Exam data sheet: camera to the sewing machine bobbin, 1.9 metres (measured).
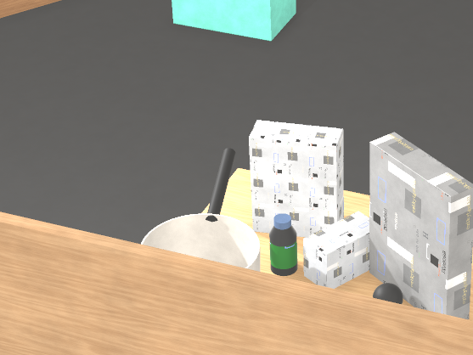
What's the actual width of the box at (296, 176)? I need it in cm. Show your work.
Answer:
Depth ≈ 273.6 cm
Edge pixels: (250, 178), (343, 178)
Apparent size = 343 - 250 = 93 px
Focal length ≈ 1550 px
Real size = depth · apparent size / focal length = 273.6 · 93 / 1550 = 16.4 cm
